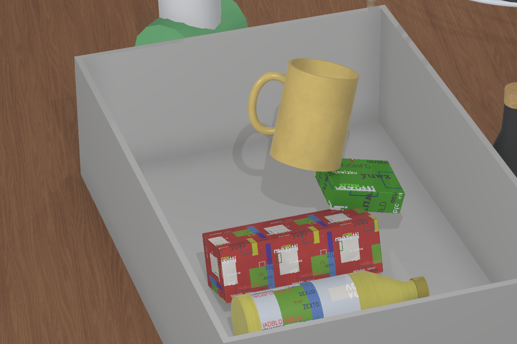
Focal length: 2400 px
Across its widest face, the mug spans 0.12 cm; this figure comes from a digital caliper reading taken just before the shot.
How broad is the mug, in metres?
About 0.12 meters, going by the photo. Is 0.12 cm a typo?
